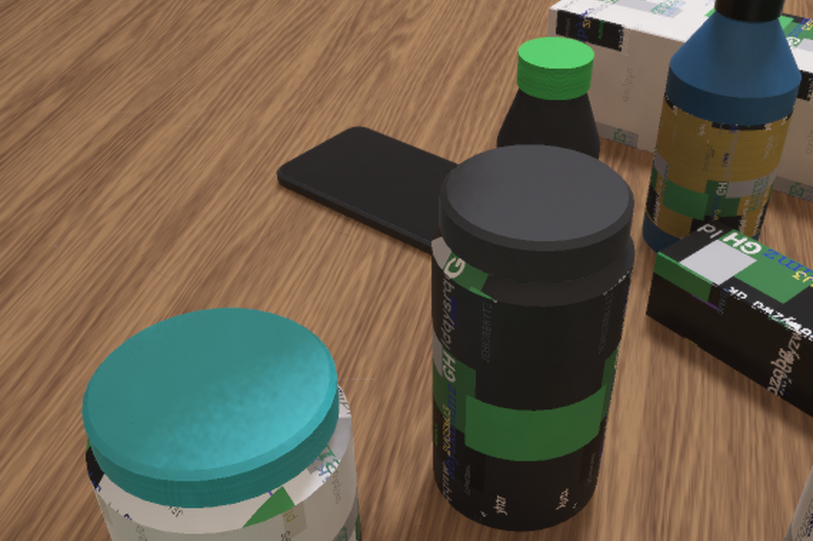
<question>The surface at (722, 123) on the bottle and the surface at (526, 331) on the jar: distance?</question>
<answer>20.1 centimeters</answer>
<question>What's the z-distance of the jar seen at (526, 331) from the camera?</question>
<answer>28.4 centimeters</answer>
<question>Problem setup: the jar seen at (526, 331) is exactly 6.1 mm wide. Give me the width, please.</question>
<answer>6.1 mm can't be right. It looks like about 6.1 centimeters.</answer>
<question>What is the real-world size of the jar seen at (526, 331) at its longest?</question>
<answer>13.8 centimeters</answer>
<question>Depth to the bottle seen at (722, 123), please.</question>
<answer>43 centimeters</answer>
